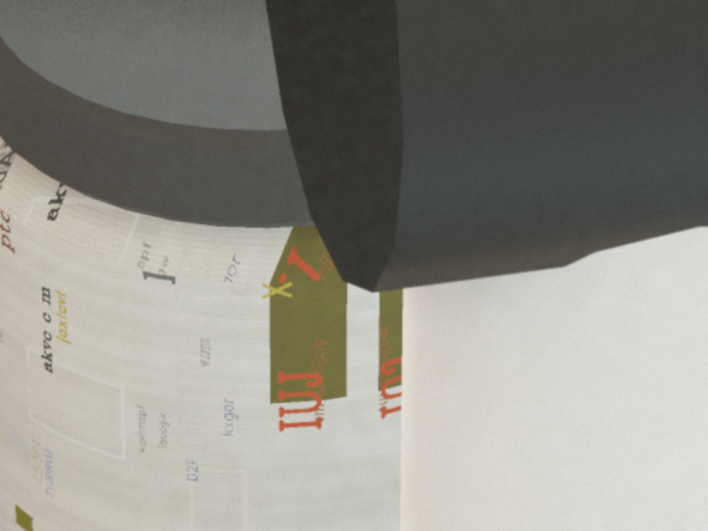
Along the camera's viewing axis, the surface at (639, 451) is 22 inches out.
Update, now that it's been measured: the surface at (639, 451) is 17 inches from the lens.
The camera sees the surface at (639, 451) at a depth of 17 inches.
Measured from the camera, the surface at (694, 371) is 17 inches away.
